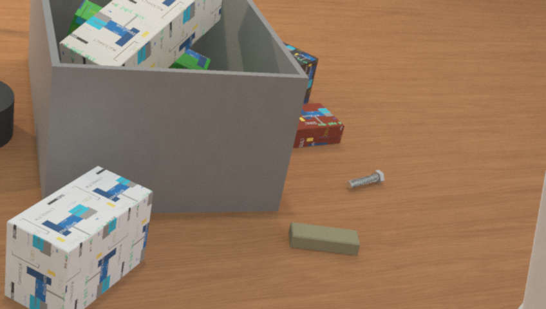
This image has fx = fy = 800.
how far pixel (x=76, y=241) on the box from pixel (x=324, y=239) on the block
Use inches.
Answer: Somewhere around 11.4 inches.
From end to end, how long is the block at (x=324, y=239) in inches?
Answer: It measures roughly 3.1 inches.
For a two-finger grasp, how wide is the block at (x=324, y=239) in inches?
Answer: Looks like 1.1 inches.
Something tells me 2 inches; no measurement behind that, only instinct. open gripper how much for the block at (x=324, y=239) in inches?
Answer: My estimate is 1.1 inches.
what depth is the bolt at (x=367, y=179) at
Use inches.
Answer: Close to 39.2 inches.
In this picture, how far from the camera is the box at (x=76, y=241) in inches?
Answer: Somewhere near 26.3 inches.
